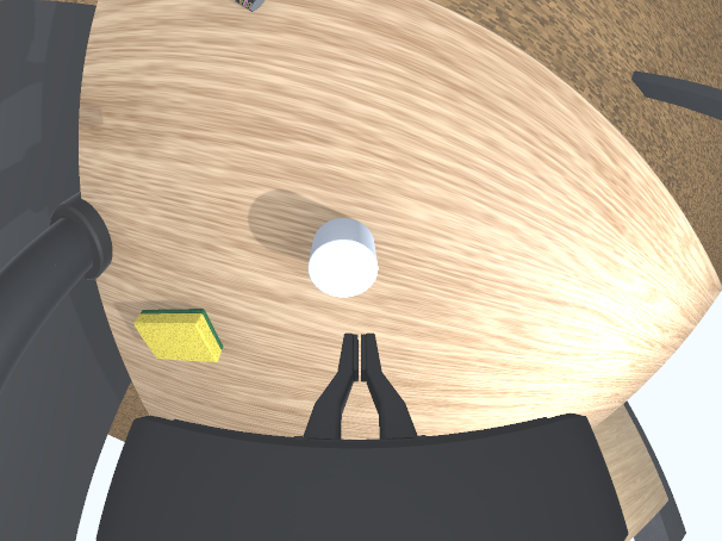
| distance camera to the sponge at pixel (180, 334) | 261 mm |
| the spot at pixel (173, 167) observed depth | 191 mm |
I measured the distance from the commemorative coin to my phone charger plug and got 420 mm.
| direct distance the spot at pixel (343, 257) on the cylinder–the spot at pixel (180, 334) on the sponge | 198 mm |
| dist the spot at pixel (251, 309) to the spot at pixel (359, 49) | 242 mm |
